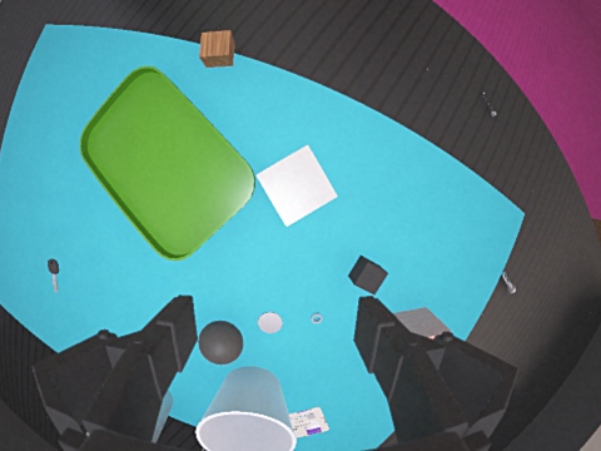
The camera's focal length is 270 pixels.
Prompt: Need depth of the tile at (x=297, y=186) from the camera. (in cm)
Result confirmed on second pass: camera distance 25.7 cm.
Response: 25.7

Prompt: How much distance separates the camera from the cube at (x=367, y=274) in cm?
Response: 25.4

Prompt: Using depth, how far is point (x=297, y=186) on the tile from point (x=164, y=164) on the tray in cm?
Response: 13.5

